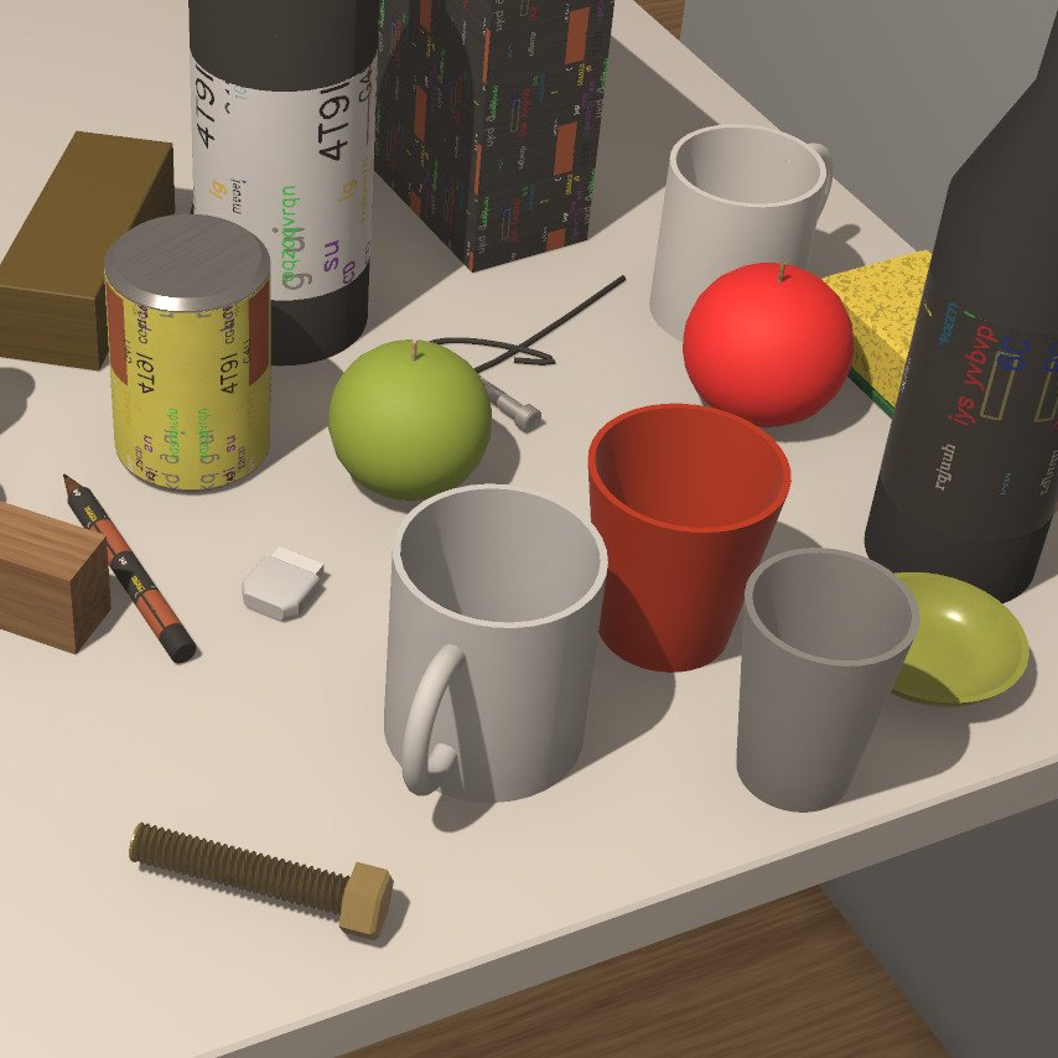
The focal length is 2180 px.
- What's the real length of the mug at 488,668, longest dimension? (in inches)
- about 5 inches
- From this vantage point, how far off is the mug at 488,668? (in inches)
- about 32.4 inches
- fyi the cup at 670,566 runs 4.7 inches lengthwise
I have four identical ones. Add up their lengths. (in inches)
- 18.8 inches
